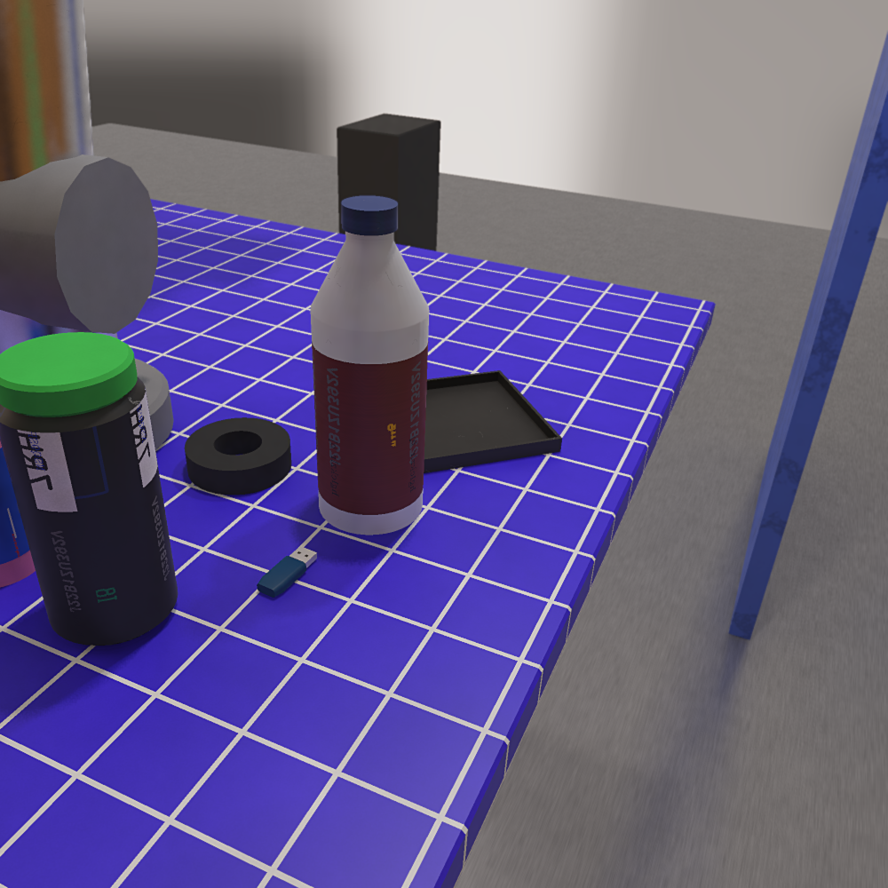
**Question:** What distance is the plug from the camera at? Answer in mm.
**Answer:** 468

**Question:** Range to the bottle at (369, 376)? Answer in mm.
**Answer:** 457

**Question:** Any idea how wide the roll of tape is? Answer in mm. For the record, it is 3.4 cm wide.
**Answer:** 34

